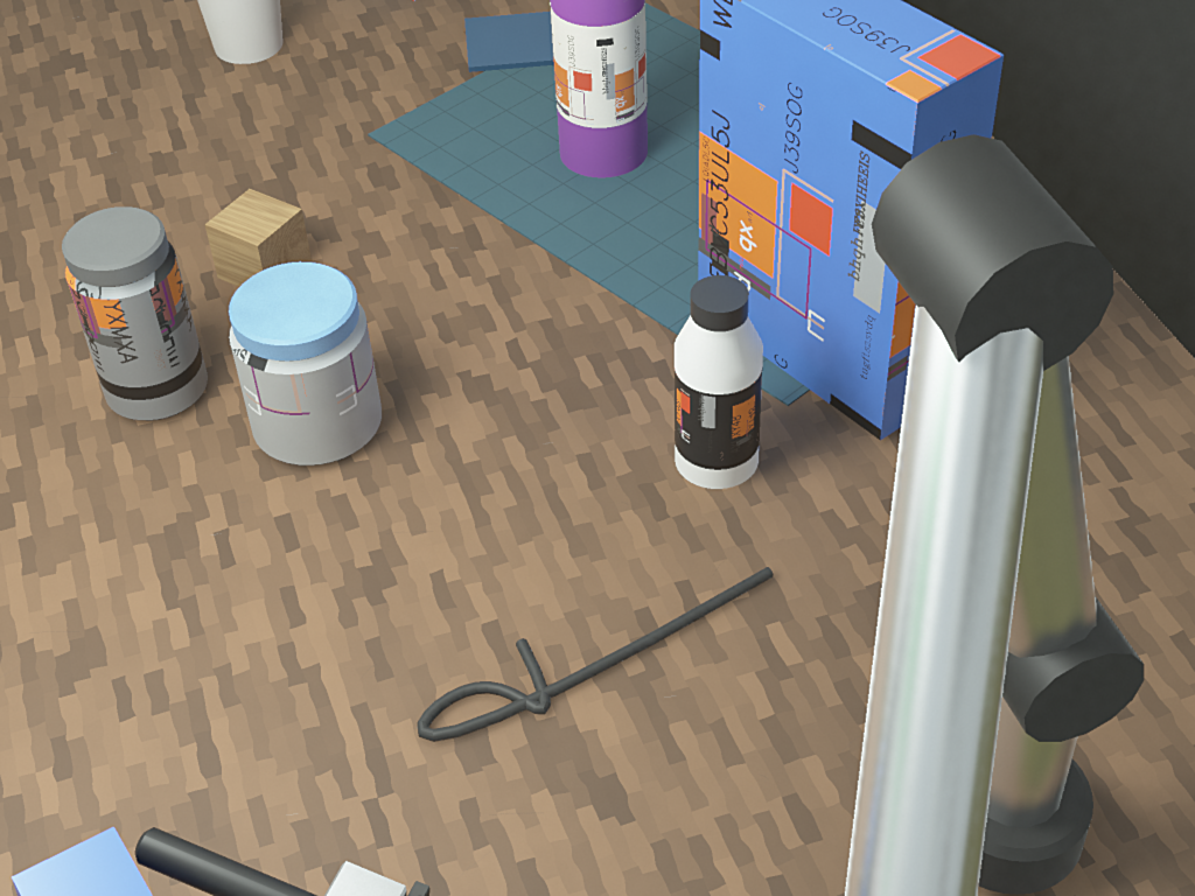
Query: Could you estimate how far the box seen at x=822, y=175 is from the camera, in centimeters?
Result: 90.7
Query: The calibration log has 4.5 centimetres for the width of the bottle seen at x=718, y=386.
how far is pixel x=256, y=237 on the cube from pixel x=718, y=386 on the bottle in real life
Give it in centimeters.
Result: 32.7
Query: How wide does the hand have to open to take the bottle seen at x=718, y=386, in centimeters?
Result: 4.5
